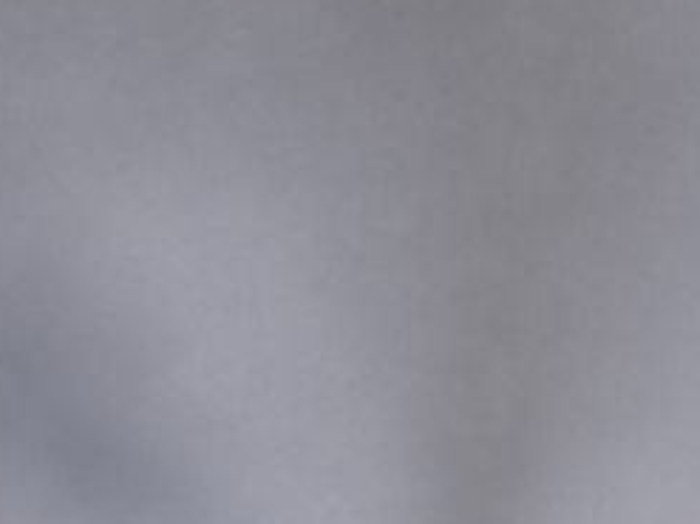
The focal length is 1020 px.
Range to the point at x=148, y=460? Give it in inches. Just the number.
4.5

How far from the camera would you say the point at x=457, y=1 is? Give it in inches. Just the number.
4.3

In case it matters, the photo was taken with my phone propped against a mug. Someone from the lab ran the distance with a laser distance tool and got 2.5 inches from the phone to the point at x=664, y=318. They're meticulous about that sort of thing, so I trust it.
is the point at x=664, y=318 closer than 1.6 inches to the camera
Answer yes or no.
No

